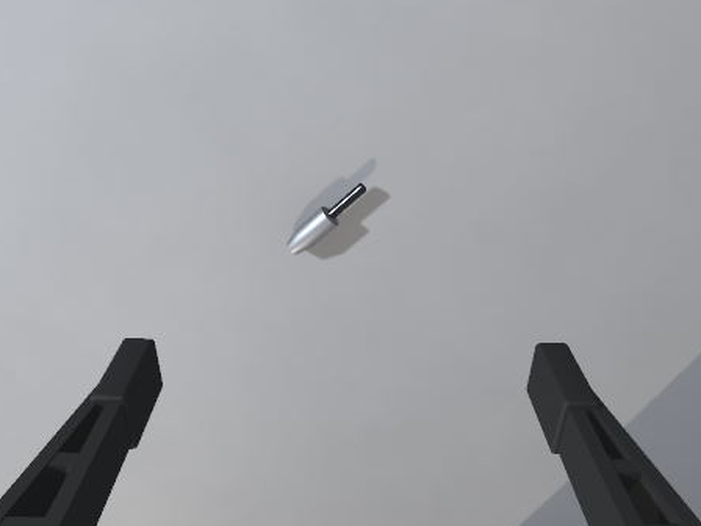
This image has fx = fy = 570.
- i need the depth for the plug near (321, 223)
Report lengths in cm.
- 21.8 cm
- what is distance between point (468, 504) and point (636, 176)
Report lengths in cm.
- 20.2 cm
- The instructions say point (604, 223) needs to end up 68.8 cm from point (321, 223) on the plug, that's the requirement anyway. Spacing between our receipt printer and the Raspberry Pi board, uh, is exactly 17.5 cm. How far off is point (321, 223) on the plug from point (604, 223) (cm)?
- 11.5 cm
